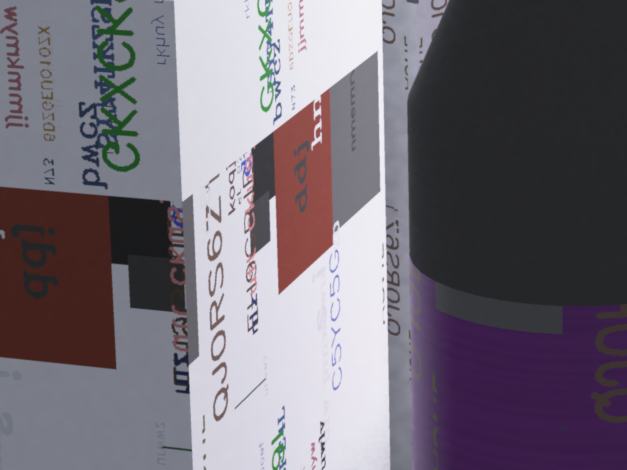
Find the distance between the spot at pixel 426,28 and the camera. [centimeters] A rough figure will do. 84
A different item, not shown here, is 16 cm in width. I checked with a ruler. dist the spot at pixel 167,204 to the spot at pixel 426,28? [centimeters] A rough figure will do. 17
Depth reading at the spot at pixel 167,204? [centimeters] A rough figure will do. 70
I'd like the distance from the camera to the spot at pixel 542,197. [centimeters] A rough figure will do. 64
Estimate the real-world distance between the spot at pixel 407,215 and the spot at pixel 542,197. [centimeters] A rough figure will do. 22
